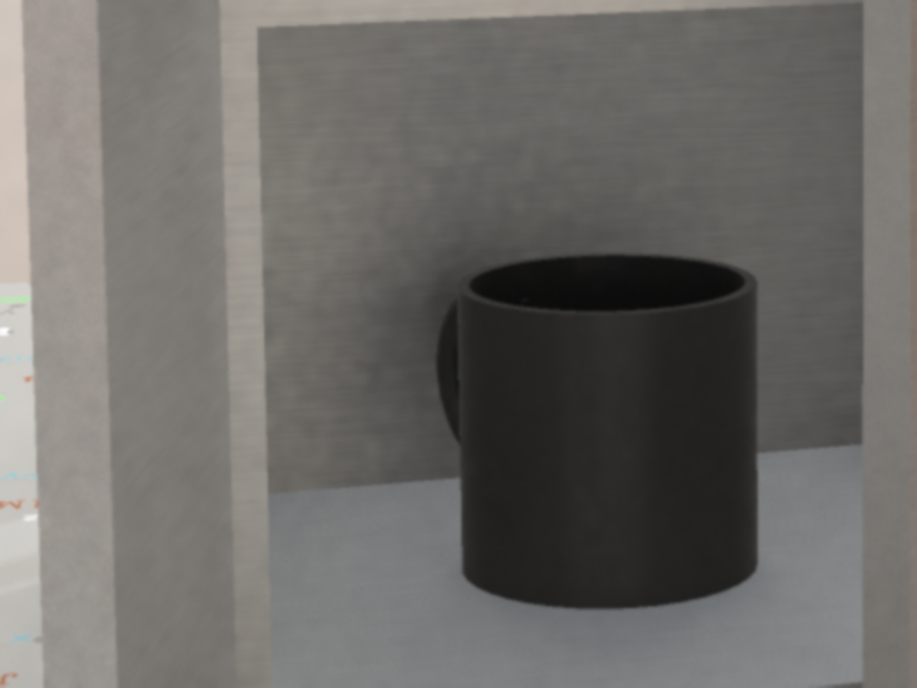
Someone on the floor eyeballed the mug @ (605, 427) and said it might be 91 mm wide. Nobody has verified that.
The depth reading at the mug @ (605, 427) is 830 mm.
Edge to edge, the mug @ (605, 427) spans 81 mm.
